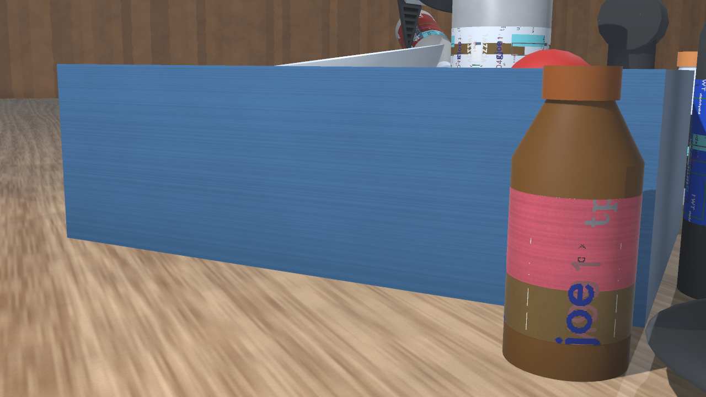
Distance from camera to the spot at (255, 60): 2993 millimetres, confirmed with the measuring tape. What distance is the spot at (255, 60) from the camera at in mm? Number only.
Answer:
2993
